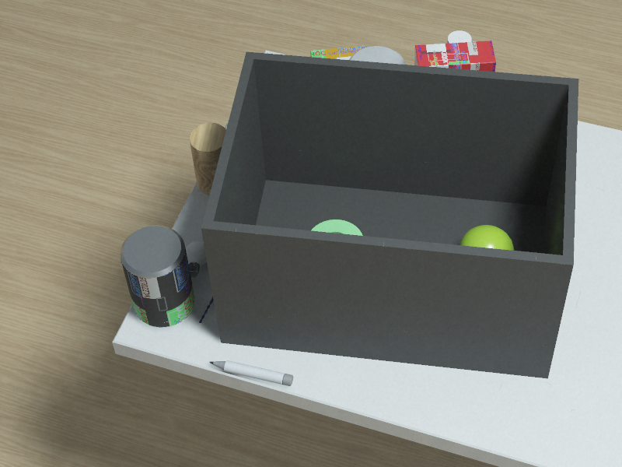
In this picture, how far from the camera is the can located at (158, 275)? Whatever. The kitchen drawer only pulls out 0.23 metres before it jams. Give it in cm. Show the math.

Real size ~ 12.5 cm
Edges: (147, 226), (167, 326)
Size in the image = sqrt((167 - 147)**2 + (326 - 226)**2) = 102 px
Focal length ~ 1240 px
Depth = focal length * real size / size in the image = 1240 * 12.5 / 102 = 152.0 cm
